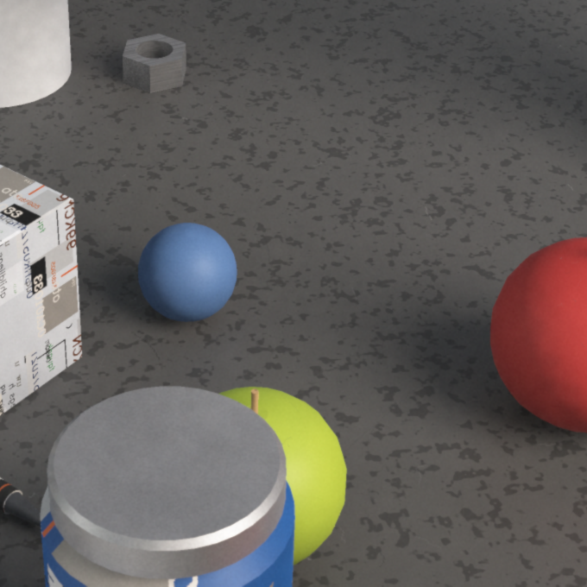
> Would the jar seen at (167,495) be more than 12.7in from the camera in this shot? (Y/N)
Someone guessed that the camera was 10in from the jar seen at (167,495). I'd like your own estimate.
Y
